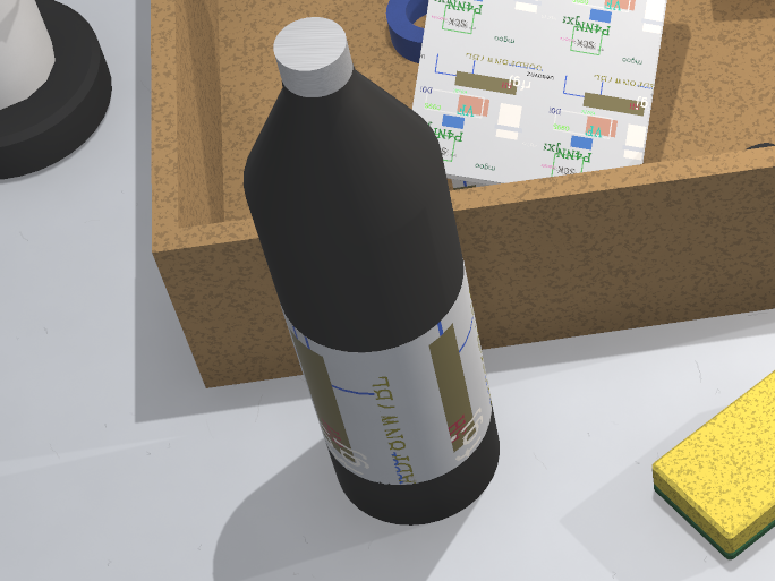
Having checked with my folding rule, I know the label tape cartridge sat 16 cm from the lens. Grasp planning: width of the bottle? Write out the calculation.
Depth ~ 95.0 cm
Endpoints: (278, 299), (458, 241)
Span in the image = sqrt((458 - 278)**2 + (299 - 241)**2) = 189 px
Focal length ~ 2100 px
Real span = depth * span in the image / focal length = 95.0 * 189 / 2100 = 8.6 cm
